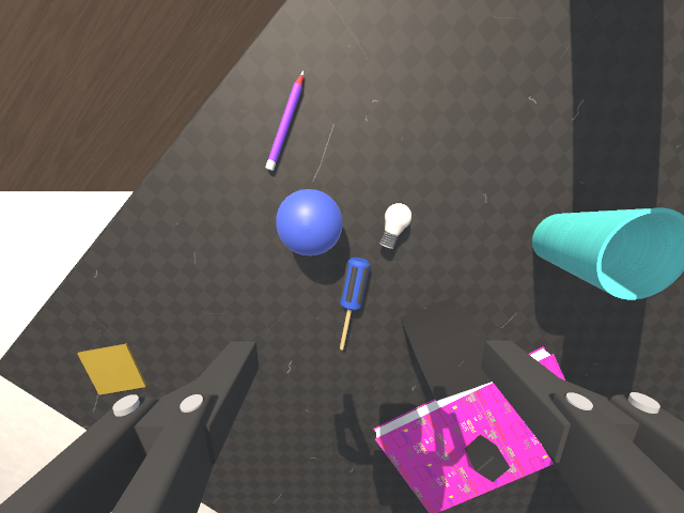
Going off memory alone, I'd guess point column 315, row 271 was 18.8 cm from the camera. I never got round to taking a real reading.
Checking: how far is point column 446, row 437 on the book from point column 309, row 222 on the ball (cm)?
30
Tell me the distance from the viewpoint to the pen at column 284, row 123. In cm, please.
21.5
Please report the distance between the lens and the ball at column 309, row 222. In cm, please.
18.8
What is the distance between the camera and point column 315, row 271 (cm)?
25.7
